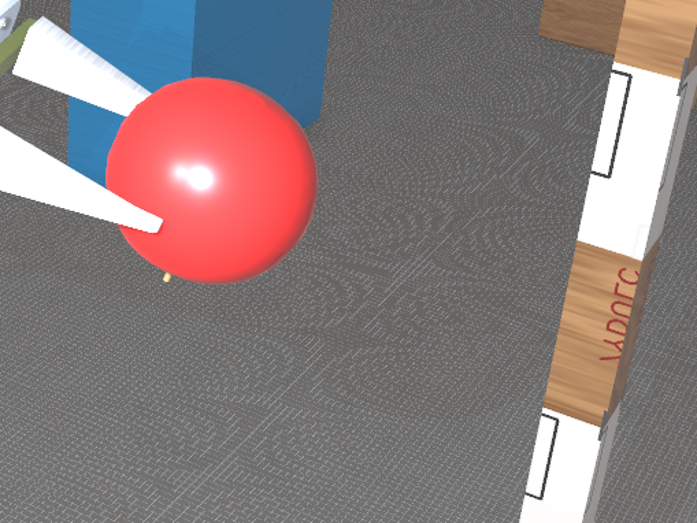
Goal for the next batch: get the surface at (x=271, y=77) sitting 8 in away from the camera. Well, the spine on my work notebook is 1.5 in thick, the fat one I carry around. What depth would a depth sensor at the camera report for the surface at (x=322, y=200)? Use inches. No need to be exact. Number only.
103

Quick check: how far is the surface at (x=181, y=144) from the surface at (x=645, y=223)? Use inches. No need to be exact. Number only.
23

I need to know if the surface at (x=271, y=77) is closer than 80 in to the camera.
No.

